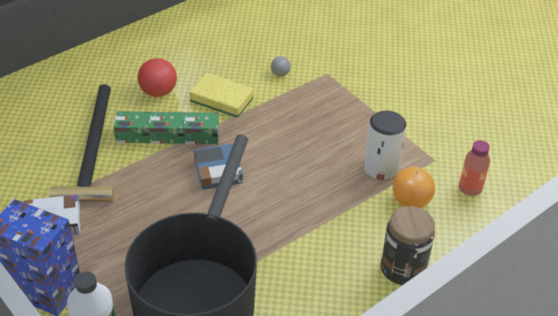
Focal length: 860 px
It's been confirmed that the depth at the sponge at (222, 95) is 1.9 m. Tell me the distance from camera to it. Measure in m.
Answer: 1.9 meters
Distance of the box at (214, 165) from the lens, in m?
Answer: Approximately 1.74 meters
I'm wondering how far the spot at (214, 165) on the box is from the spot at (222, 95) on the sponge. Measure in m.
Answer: Approximately 0.23 meters
